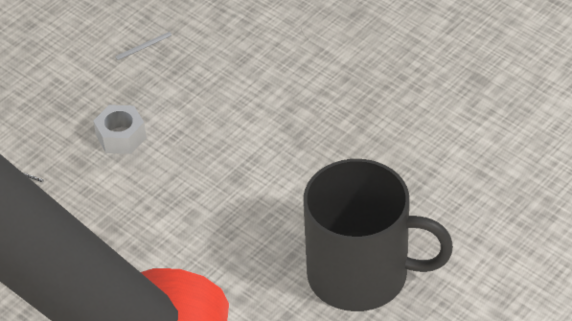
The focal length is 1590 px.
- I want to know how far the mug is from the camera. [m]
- 1.3 m.
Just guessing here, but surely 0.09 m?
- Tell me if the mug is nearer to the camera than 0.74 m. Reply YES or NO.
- NO.
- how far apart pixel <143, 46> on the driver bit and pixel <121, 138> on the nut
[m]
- 0.13 m.
